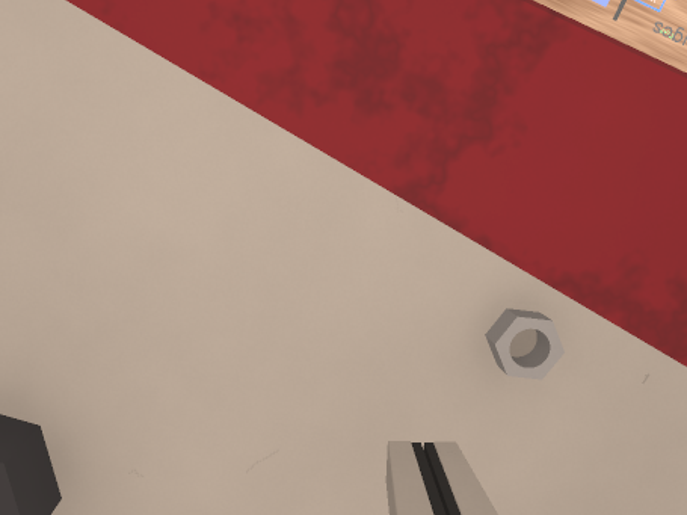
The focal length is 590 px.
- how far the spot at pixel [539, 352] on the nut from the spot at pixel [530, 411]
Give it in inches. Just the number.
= 0.7
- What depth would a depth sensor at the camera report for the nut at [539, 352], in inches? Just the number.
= 6.4
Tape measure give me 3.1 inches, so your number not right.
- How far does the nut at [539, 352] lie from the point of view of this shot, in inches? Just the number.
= 3.1
